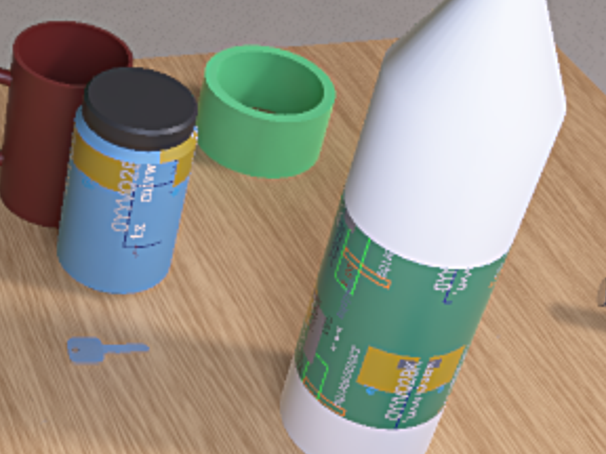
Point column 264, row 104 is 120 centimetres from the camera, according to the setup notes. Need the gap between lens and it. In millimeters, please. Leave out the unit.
1200

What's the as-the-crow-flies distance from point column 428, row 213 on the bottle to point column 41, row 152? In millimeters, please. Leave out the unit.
333

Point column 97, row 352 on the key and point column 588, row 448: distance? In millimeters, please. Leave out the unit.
340

